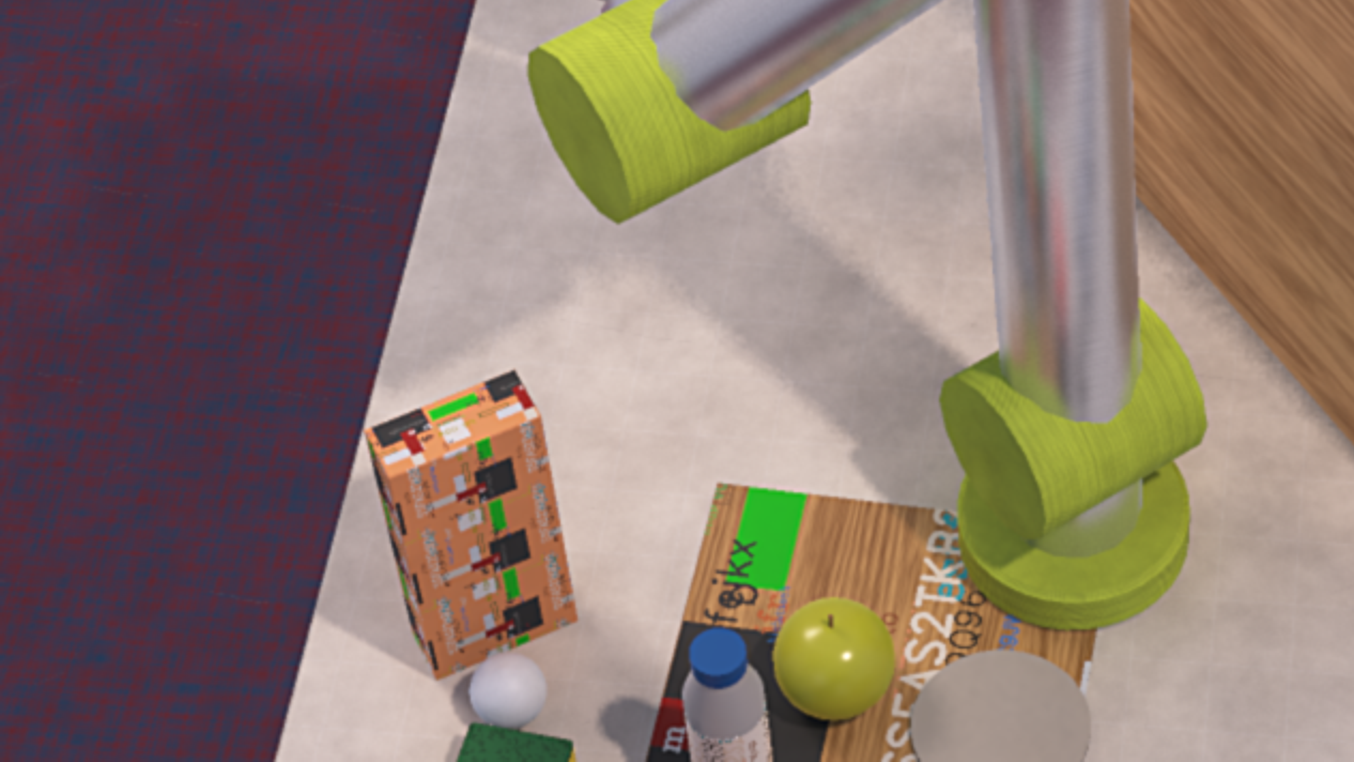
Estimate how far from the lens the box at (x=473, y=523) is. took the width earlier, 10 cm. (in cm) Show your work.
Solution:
Physical size = 10.0 cm (as stated)
Opposite edges: (391, 545), (557, 505)
Size in the image = √((557 - 391)² + (545 - 505)²) = 171 px
Focal length ≈ 3810 px
Depth = focal length × physical size / size in the image = 3810 × 10.0 / 171 = 222.8 cm
